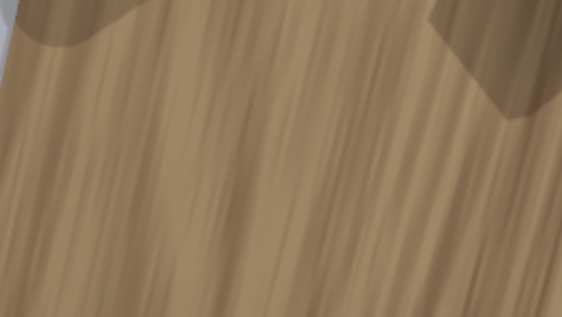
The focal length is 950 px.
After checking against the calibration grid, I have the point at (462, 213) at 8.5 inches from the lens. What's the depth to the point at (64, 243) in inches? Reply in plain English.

9.3 inches.

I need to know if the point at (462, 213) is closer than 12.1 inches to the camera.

Yes

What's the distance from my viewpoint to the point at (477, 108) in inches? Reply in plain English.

8.5 inches from the camera.

